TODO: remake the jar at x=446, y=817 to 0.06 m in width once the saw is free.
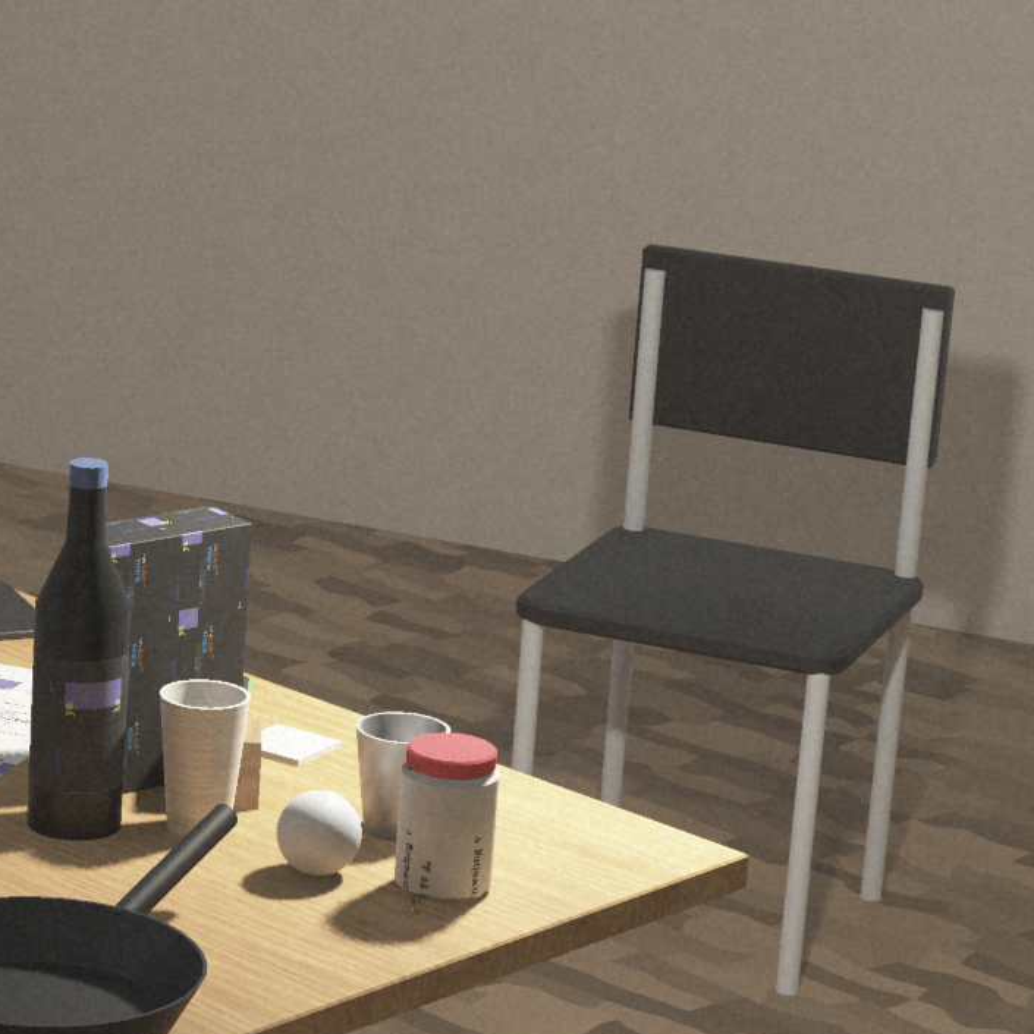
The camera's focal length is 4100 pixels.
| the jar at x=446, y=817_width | 0.07 m. |
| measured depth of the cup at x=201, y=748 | 3.24 m. |
